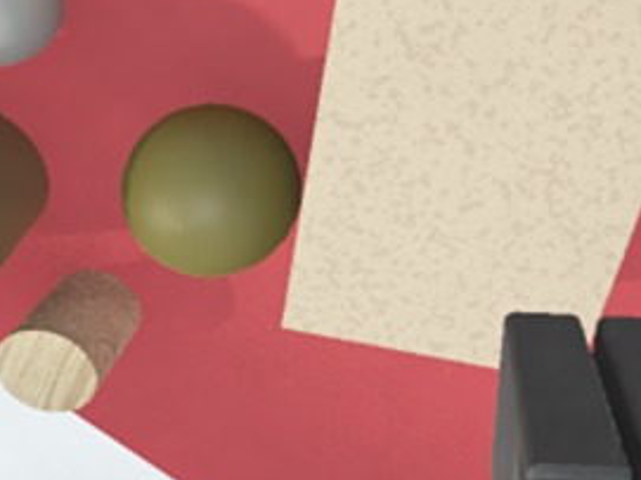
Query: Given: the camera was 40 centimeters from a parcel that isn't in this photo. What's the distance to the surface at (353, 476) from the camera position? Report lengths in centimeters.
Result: Approx. 32.5 centimeters.
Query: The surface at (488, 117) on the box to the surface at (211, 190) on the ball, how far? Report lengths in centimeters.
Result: Approx. 8.2 centimeters.
